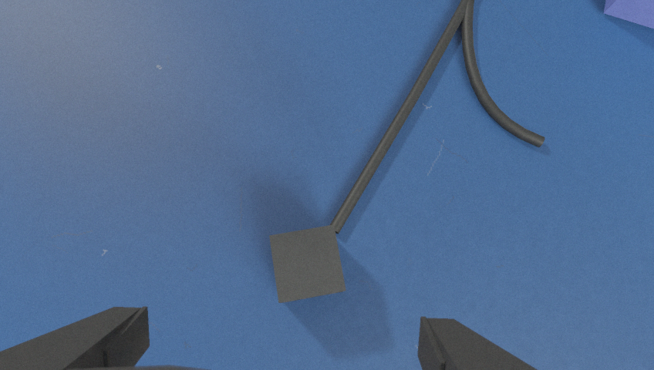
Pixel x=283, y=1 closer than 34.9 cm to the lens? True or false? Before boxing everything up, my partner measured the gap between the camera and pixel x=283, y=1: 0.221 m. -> True.
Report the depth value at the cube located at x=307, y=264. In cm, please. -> About 15.9 cm.
